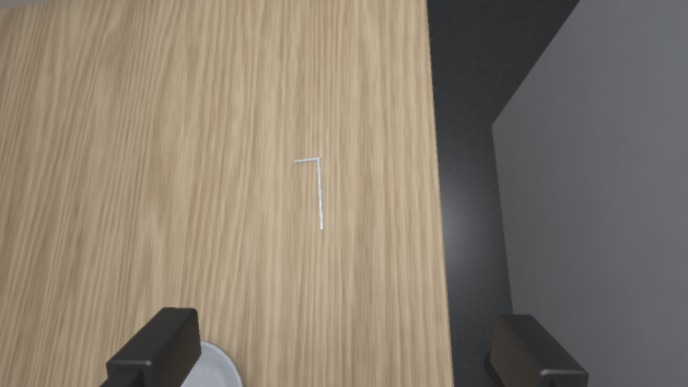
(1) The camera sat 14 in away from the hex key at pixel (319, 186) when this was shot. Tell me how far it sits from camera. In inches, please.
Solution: 14 in.
